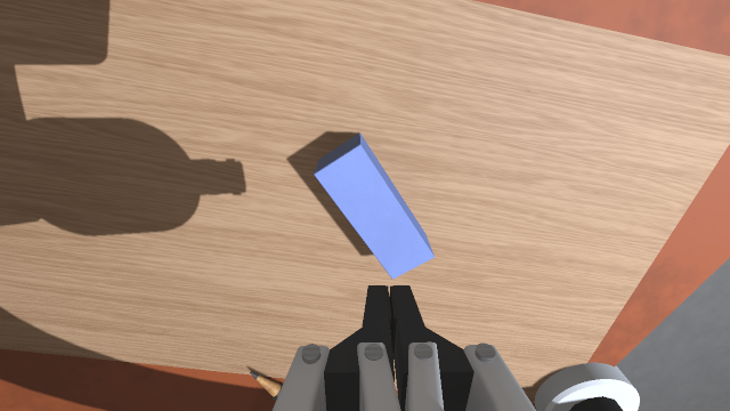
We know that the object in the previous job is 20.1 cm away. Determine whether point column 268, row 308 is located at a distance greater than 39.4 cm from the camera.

No.

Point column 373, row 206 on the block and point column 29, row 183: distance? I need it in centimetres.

23.9 cm or so.

